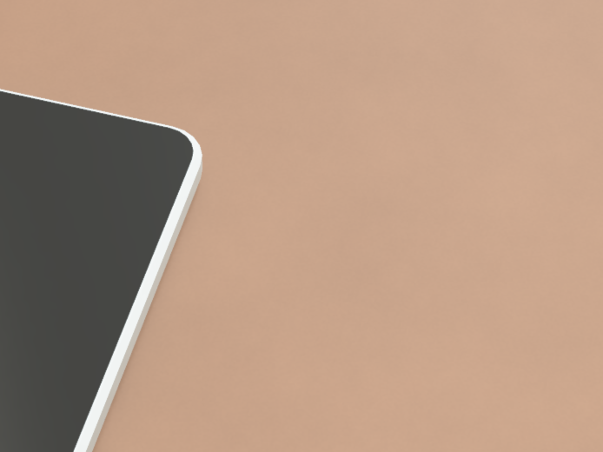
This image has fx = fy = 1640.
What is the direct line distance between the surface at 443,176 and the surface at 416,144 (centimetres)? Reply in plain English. Between the surface at 443,176 and the surface at 416,144, the distance is 1.2 centimeters.
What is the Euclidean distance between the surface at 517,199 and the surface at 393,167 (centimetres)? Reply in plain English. In the real scene, the surface at 517,199 and the surface at 393,167 are separated by 3.1 centimeters, point to point.
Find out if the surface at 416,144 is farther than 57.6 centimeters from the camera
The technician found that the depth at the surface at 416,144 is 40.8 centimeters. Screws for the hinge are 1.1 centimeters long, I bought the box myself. No
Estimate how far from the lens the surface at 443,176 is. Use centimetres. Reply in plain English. The surface at 443,176 has a depth from the camera of 40.2 centimeters.
